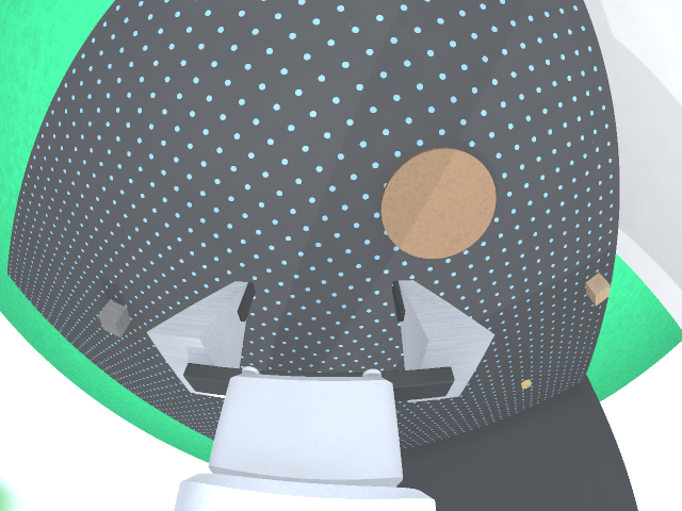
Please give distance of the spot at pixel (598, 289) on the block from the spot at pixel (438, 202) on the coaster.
0.241 m
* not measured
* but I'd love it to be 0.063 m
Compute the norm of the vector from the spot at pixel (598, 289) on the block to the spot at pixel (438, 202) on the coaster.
0.241 m
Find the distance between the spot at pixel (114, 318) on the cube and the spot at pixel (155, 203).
0.177 m
